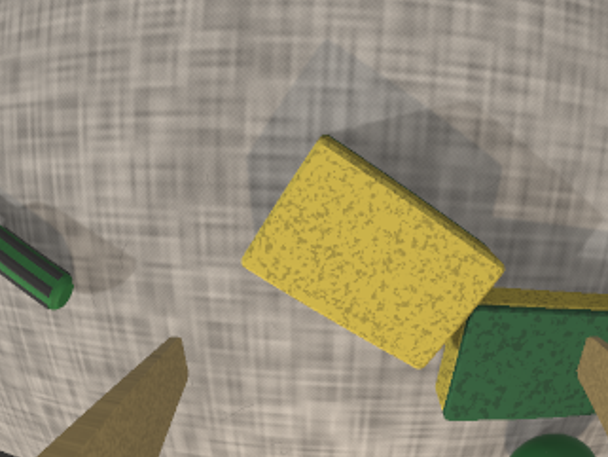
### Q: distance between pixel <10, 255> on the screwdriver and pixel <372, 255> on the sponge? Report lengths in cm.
approximately 19.7cm

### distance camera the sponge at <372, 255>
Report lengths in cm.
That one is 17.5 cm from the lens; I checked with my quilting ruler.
17.5cm

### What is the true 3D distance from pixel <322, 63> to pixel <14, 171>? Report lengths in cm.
approximately 18.5cm

